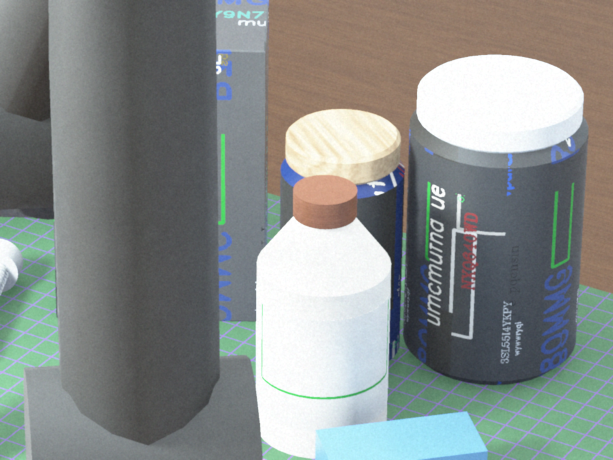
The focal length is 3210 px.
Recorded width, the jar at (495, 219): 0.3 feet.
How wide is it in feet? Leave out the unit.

0.3

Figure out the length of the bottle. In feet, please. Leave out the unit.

0.4

